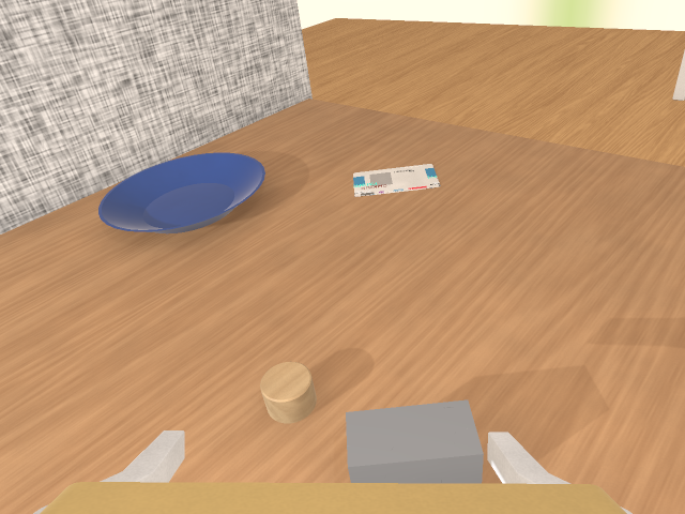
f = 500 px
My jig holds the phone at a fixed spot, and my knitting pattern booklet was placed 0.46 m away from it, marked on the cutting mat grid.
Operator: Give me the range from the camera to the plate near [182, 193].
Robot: About 0.55 m.
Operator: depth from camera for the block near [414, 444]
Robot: The camera is 0.23 m from the block near [414, 444].
